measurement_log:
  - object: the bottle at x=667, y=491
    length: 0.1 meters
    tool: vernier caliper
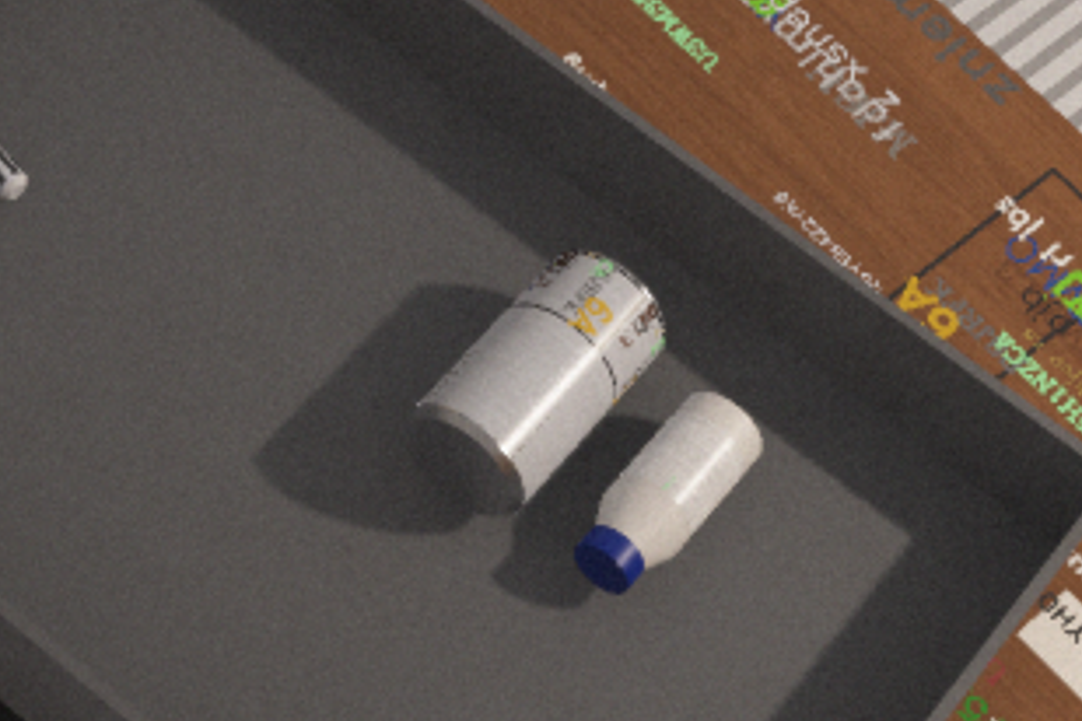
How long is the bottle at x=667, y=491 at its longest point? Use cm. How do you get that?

Actual size ~ 10.0 cm (from the question)
No estimate is needed, so the answer is 10.0 cm.
